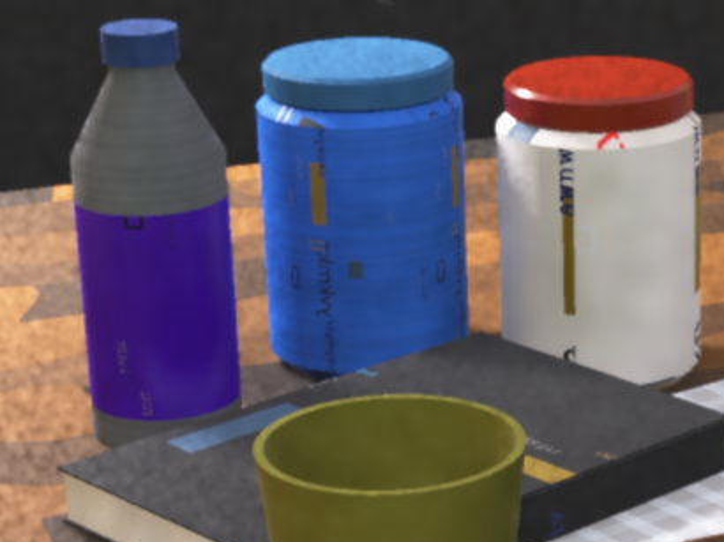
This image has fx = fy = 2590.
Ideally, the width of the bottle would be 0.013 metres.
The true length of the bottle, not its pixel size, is 0.165 metres.
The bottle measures 0.061 metres across.
